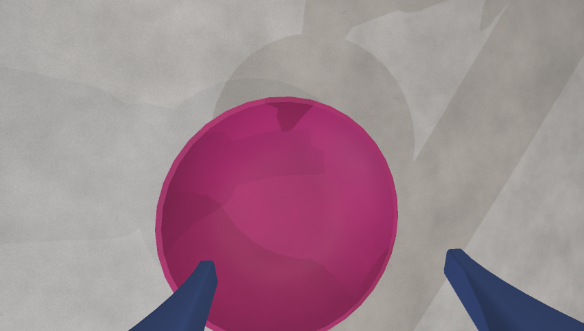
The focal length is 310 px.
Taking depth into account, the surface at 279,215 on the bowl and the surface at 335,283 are 2.3 inches apart.
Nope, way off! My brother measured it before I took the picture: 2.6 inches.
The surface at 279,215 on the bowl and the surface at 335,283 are 2.6 inches apart.
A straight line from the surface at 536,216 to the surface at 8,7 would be 17.8 inches long.
